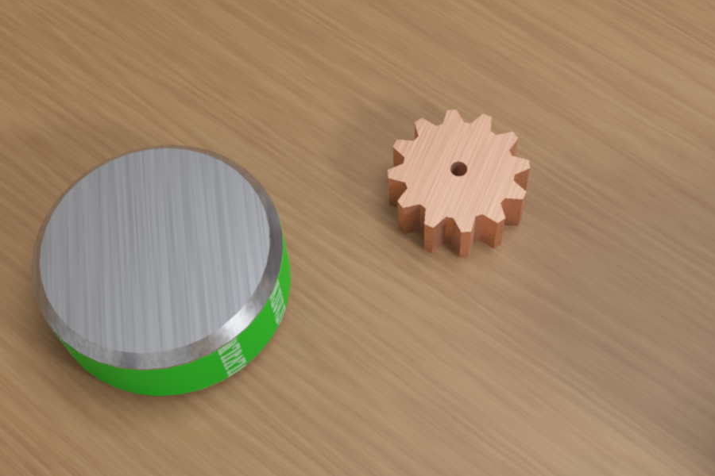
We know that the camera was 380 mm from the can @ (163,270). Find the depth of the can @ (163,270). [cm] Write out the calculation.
Depth = 38.0 cm (as stated)
So the depth is 38.0 cm.
